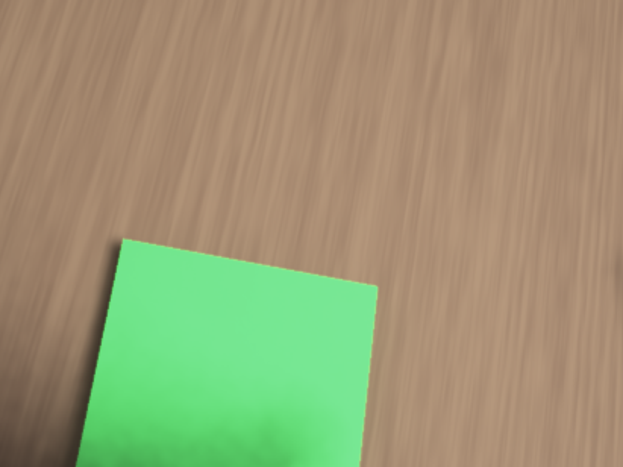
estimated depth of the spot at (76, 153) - 6.3 inches
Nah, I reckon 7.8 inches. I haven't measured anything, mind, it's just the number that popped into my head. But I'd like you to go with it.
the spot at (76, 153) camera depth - 6.3 inches
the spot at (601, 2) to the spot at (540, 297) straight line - 5 inches
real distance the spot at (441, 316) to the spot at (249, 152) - 3.2 inches
